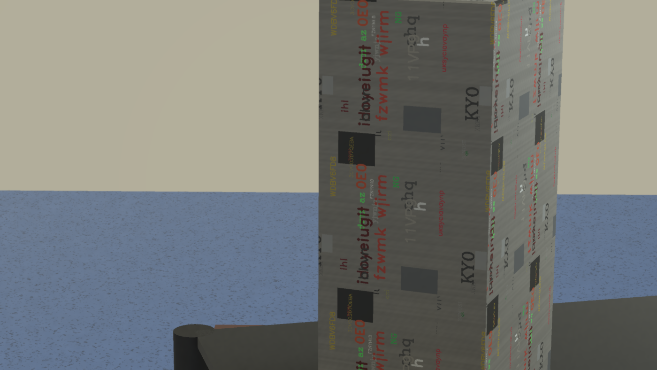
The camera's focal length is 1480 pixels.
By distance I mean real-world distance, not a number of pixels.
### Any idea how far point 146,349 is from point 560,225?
~166 centimeters

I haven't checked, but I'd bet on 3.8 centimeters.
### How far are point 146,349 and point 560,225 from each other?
It's about 166 centimeters.

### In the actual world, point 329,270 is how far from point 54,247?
About 389.8 centimeters, straight-line.

